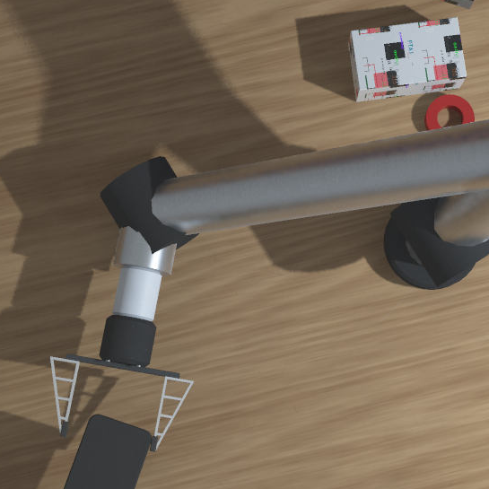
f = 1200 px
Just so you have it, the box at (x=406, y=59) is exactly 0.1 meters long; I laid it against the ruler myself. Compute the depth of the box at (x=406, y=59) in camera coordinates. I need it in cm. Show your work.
Physical size = 10.0 cm (given)
Opposite edges: (351, 66), (462, 52)
Size in pixels = √((462 − 351)² + (66 − 52)²) = 112 px
Depth = focal length × physical size ÷ size in pixels = 1200 × 10.0 ÷ 112 = 107.1 cm
